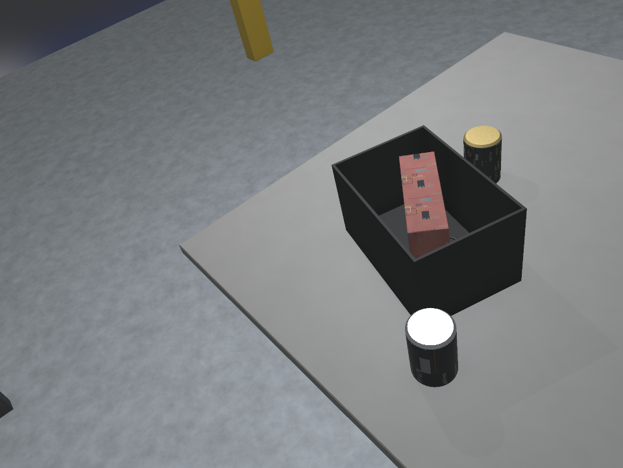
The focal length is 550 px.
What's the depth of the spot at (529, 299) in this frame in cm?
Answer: 94cm
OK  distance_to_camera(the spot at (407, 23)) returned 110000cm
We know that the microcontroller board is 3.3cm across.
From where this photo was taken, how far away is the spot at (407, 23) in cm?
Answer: It looks closer to 369.9cm, so I'd double-check that 110000cm.
